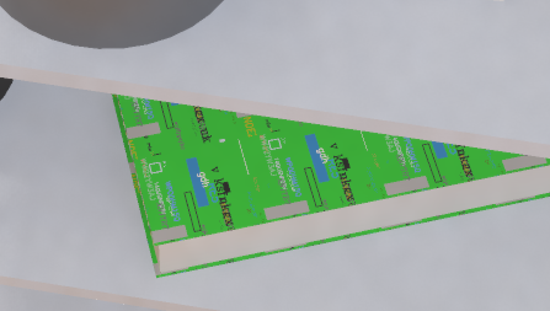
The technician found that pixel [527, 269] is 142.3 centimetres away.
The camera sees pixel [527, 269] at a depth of 142.3 centimetres.
